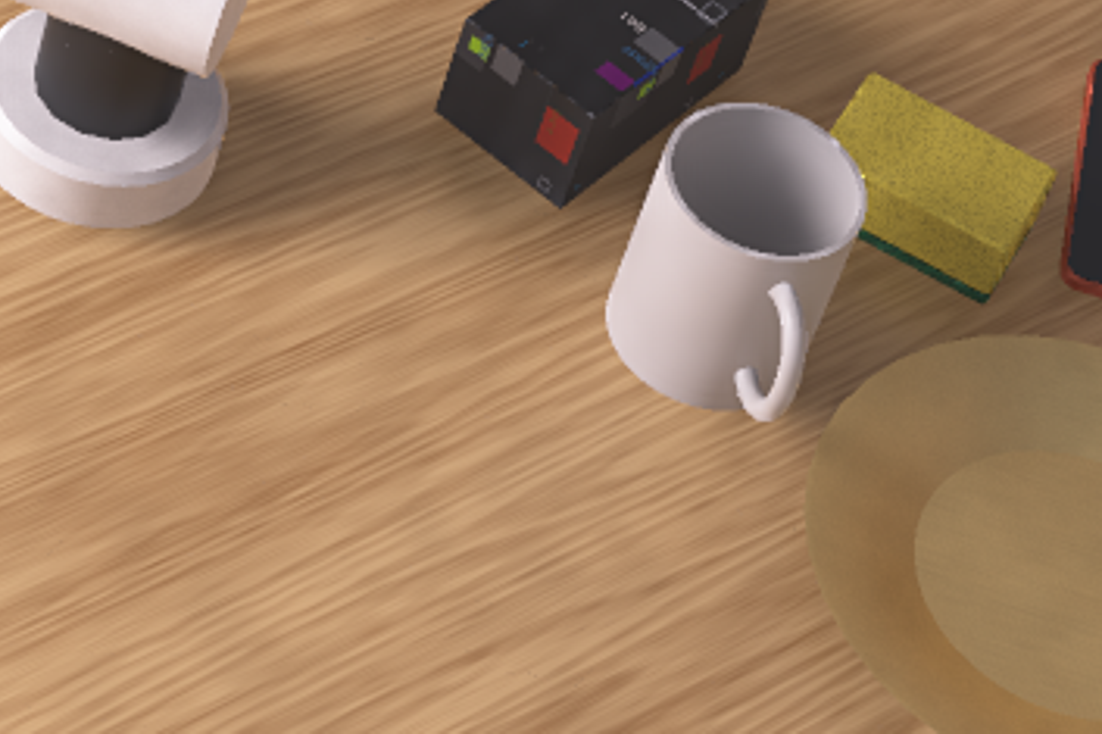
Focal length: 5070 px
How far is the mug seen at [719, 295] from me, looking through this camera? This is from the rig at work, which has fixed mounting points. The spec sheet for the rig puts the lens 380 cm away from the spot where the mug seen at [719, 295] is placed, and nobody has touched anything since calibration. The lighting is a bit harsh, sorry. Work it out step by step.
Distance = 380.0 cm (as stated)
No estimate is needed, so the answer is 380.0 cm.
